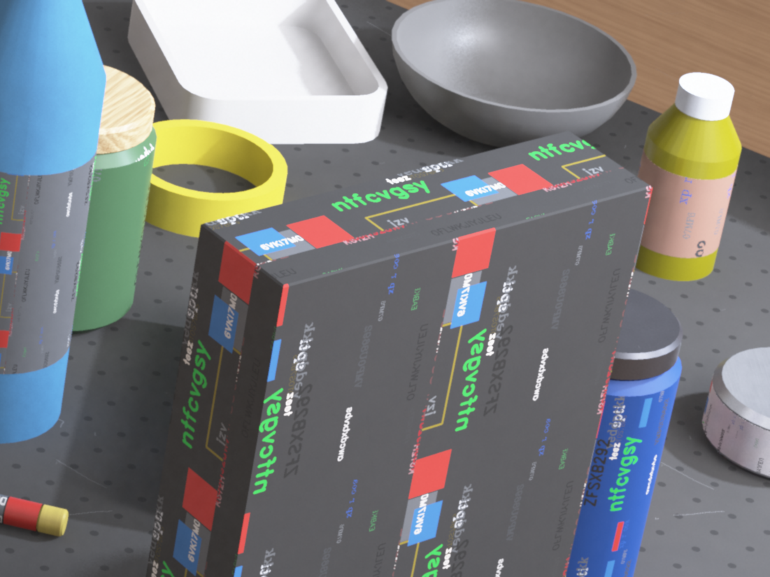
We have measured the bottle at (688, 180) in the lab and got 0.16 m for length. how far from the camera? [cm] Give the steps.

True span ≈ 16.0 cm (given)
Edge pixels: (662, 278), (709, 74)
Span in the image = √((709 - 662)² + (278 - 74)²) = 209 px
Focal length ≈ 3760 px
Depth = focal length × true span / span in the image = 3760 × 16.0 / 209 = 287.8 cm
